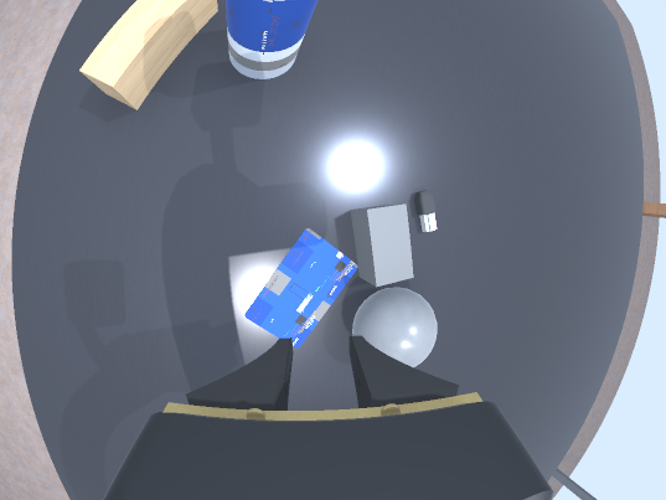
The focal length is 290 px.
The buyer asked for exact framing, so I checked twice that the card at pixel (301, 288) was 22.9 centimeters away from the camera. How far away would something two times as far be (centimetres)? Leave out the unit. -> 45.8
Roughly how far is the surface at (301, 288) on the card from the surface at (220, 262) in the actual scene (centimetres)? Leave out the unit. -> 6.7
